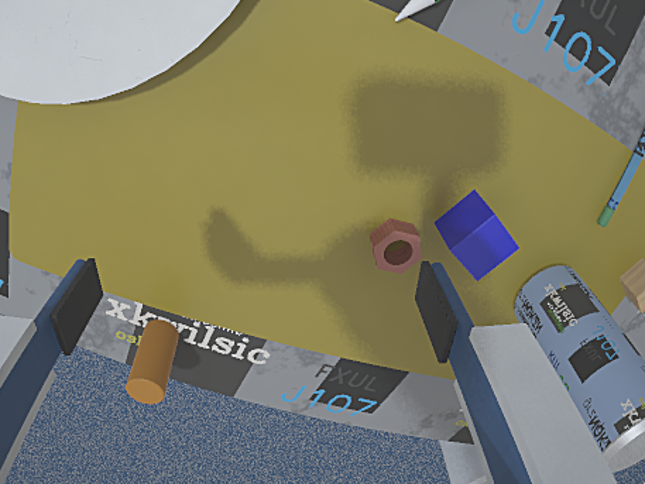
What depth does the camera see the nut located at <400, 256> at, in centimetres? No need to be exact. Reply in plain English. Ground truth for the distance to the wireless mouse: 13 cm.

25 cm from the camera.

